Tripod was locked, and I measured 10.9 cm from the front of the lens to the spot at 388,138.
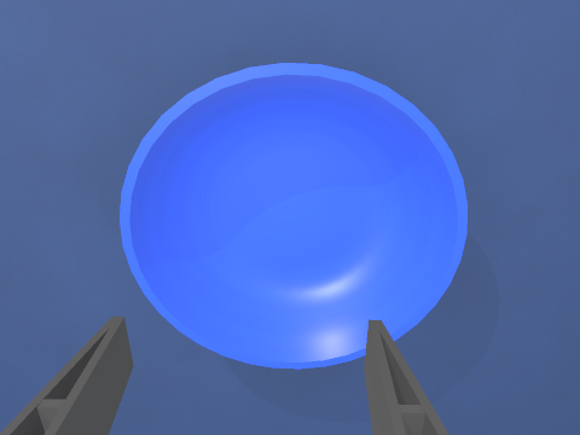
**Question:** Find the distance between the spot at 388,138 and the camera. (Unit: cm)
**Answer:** 10.9 cm

